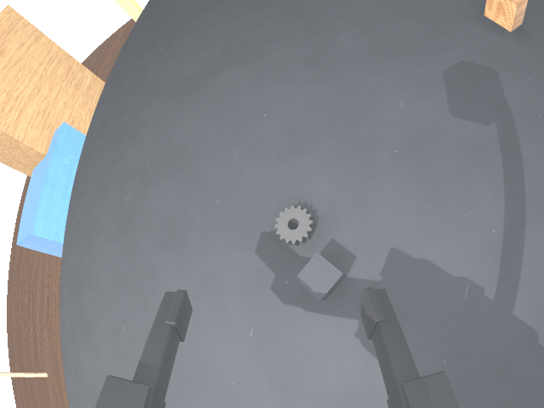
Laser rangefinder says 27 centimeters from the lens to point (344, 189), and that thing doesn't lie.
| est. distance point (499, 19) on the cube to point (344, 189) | 42 centimeters. |
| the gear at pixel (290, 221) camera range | 27.1 centimeters. |
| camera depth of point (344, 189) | 27 centimeters. |
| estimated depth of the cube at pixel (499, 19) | 23.5 centimeters. |
